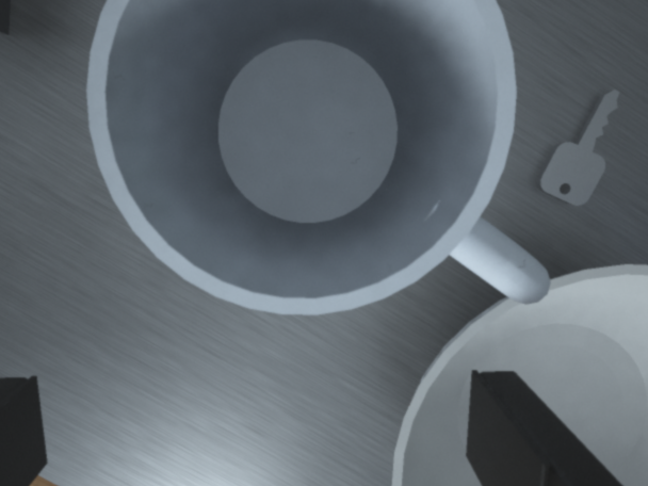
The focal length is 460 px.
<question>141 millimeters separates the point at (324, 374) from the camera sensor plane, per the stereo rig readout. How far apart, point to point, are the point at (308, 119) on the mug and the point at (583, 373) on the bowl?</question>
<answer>About 109 millimeters.</answer>
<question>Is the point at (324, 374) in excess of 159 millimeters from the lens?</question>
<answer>No.</answer>
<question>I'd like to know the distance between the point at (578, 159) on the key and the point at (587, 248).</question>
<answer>About 27 millimeters.</answer>
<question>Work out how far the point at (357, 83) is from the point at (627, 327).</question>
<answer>About 101 millimeters.</answer>
